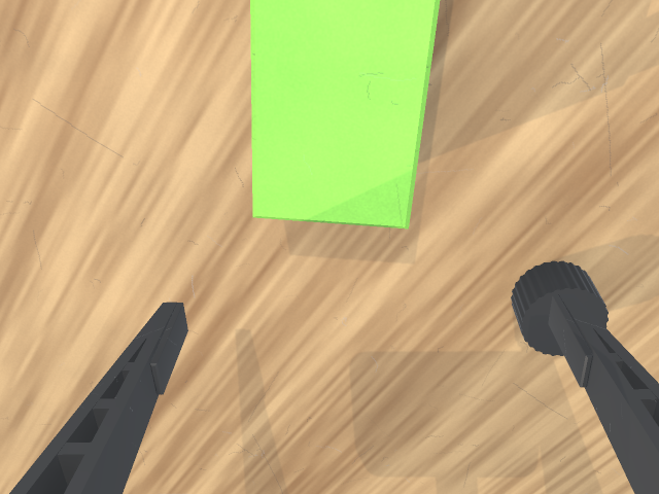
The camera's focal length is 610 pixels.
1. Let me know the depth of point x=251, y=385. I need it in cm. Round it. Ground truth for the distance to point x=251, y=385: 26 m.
It looks closer to 26 centimeters, so I'd double-check that 26 m.
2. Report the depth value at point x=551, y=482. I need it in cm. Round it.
28 centimeters
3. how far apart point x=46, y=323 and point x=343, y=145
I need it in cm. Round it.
16 centimeters
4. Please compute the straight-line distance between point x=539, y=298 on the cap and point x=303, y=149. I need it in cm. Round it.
10 centimeters
